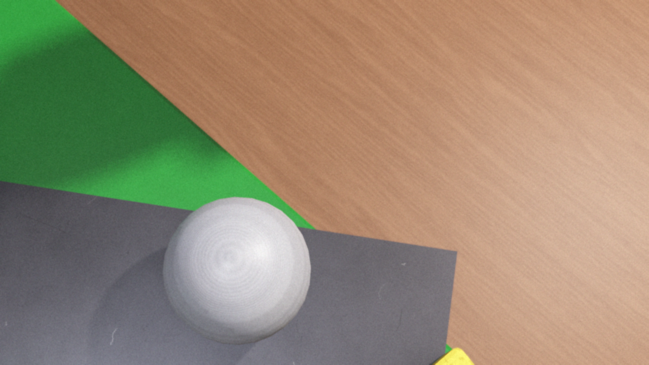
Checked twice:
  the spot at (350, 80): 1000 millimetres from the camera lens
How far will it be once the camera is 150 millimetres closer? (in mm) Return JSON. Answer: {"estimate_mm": 850}
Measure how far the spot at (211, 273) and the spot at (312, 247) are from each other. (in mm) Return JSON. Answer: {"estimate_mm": 69}
